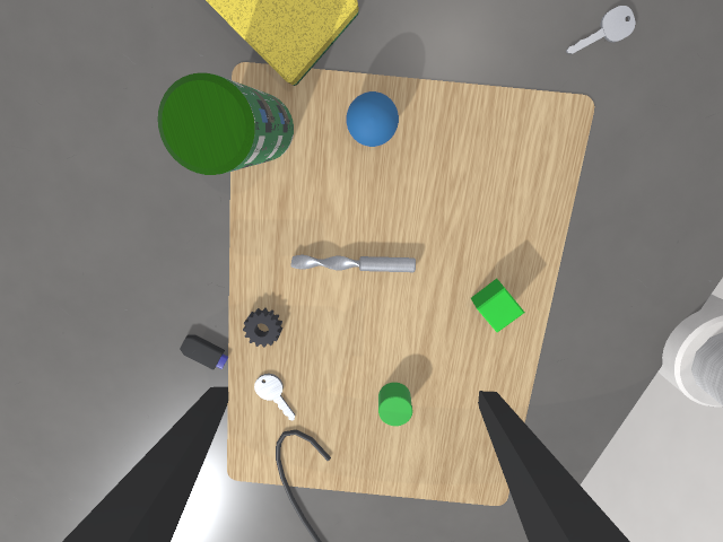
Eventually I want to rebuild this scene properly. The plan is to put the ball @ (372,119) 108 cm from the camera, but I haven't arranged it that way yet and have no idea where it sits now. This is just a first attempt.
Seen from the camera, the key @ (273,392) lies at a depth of 44 cm.
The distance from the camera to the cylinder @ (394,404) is 42 cm.
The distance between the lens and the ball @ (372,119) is 34 cm.
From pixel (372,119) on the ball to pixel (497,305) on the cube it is 18 cm.
